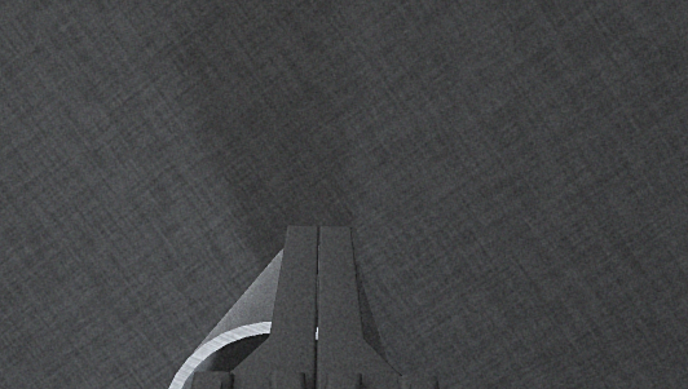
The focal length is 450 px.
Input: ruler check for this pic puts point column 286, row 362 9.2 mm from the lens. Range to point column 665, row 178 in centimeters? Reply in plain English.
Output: Approximately 21.5 centimeters.
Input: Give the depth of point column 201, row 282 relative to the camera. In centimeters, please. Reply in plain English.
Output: Estimated at 22.7 centimeters.
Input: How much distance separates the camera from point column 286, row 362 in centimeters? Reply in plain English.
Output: I think there's been a mix-up: it looks like 9.2 centimeters, not 9.2 mm.
